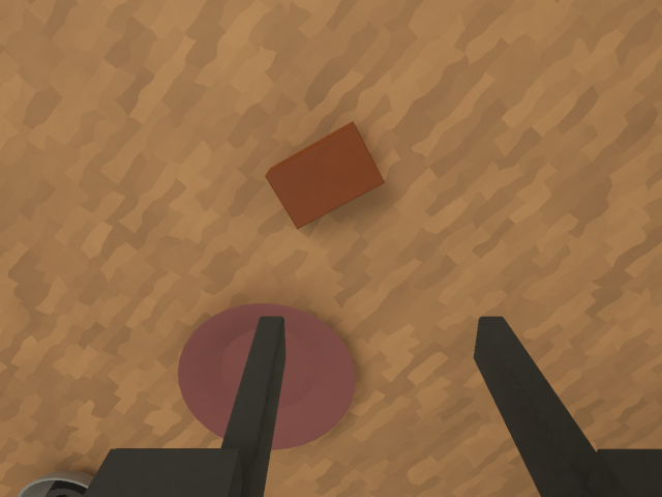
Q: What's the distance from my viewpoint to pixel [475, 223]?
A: 388 mm.
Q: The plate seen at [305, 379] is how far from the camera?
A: Close to 441 mm.
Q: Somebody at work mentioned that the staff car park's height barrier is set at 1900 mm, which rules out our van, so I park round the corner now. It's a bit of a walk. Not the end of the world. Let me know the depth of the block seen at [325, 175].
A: It's 336 mm away.
